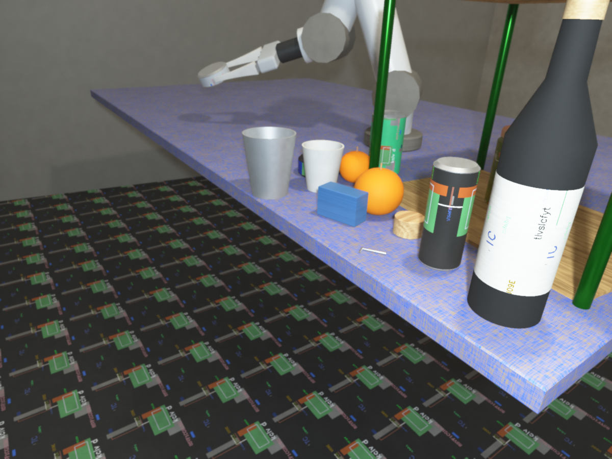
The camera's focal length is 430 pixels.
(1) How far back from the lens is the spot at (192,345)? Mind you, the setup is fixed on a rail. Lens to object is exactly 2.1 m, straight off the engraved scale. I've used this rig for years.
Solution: 2.1 m
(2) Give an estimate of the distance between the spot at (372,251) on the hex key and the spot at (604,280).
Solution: 0.37 m
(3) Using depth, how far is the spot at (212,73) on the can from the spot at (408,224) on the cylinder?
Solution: 0.99 m
